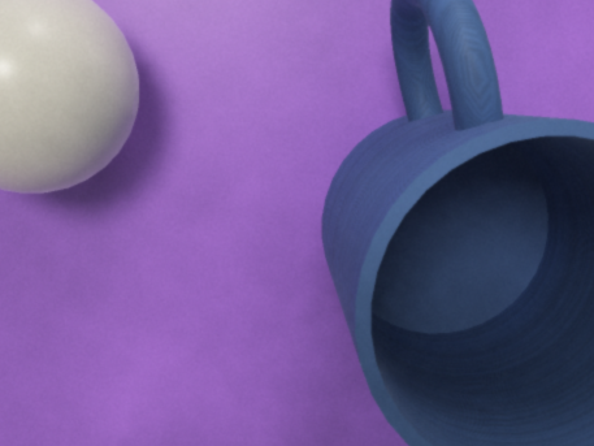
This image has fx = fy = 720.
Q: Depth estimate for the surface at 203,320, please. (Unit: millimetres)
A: 231 mm
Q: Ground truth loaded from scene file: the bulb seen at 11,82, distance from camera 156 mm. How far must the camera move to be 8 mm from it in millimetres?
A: 148 mm
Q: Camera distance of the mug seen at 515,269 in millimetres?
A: 219 mm
